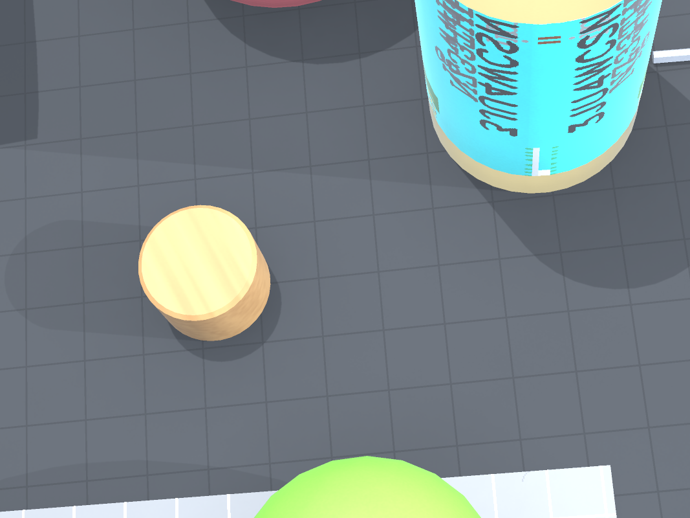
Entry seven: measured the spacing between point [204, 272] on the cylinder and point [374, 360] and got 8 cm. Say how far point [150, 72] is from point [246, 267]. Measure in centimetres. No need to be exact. I get 12 cm.
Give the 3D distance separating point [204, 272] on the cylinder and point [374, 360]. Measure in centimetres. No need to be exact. No need to estimate: it's 8 cm.
